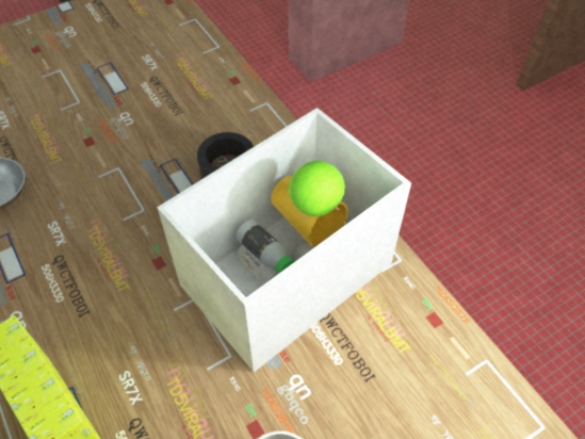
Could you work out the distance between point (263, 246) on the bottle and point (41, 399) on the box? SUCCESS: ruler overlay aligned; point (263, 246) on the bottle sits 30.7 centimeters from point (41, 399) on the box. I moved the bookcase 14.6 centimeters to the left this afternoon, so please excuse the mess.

30.7 centimeters.

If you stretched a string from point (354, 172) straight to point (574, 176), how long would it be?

Roughly 123.7 centimeters.

